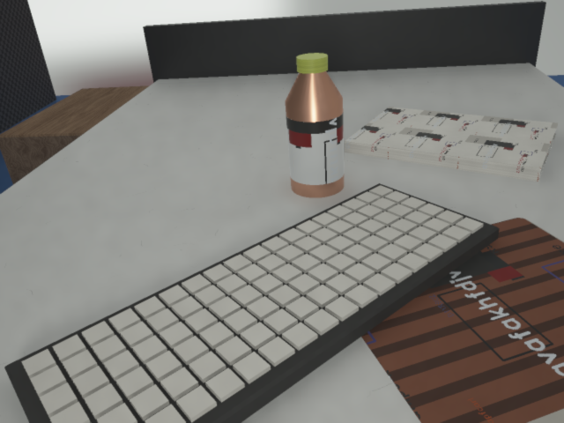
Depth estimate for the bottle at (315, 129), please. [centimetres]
48
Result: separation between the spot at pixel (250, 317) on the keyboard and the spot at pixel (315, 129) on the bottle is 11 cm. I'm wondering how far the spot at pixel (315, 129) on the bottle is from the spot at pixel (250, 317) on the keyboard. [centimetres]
11
